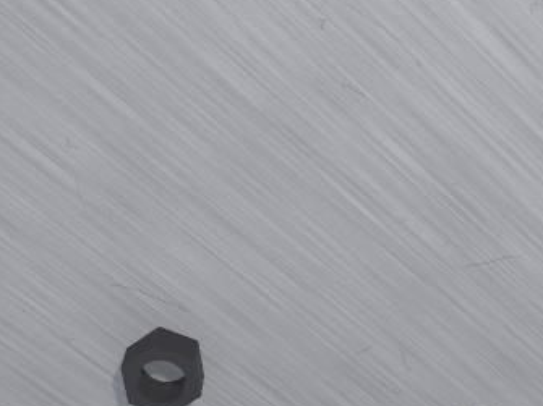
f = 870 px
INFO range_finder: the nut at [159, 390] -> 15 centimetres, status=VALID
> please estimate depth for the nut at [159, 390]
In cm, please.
15 centimetres.
